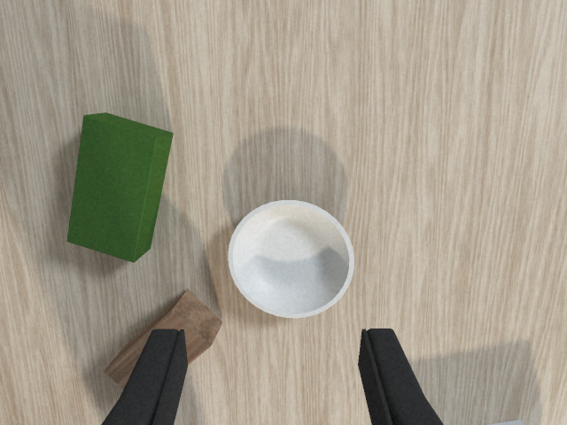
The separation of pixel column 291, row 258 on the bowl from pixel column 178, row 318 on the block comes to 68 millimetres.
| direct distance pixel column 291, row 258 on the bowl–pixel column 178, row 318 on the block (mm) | 68 |
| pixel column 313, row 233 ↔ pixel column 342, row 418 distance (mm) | 123 |
